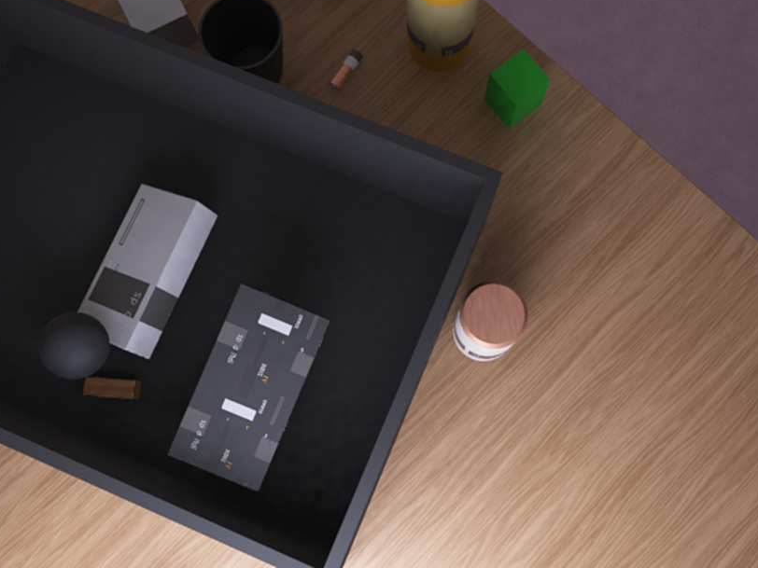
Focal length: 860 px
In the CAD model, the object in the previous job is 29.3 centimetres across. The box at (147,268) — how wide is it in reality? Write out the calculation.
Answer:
Depth ≈ 91.2 cm
Edge pixels: (108, 250), (183, 286)
Size in the image = √((183 − 108)² + (286 − 250)²) = 83 px
Real size = depth × size in the image / focal length = 91.2 × 83 / 860 = 8.8 cm
